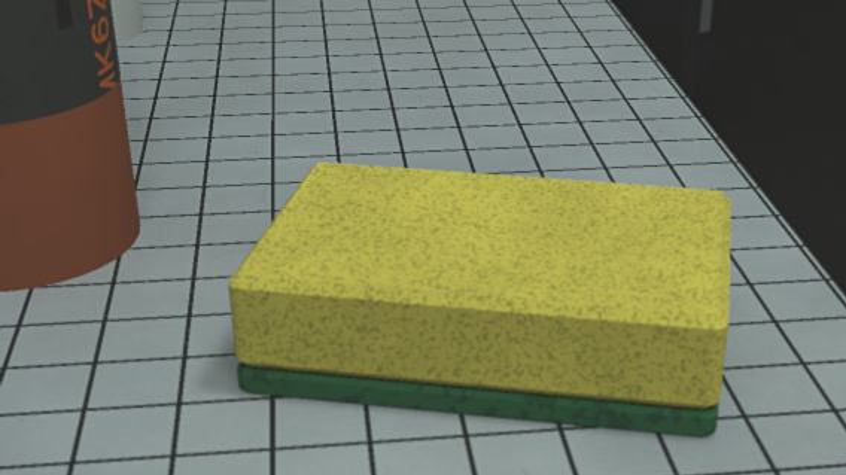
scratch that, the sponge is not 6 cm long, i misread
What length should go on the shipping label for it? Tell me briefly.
Estimated 9.5 cm.
